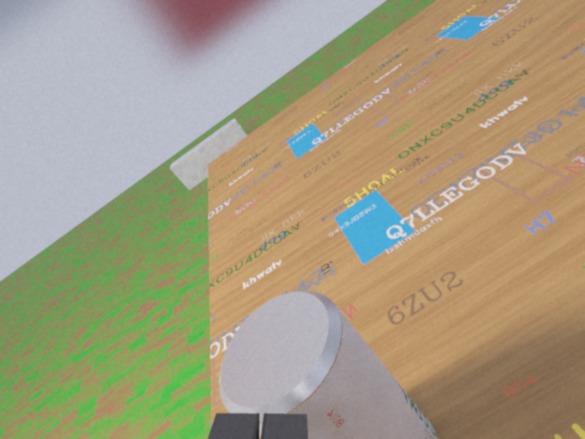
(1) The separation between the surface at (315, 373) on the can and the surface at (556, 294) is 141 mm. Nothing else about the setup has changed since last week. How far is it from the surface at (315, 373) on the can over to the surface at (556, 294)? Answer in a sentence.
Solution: It comes to 141 mm.
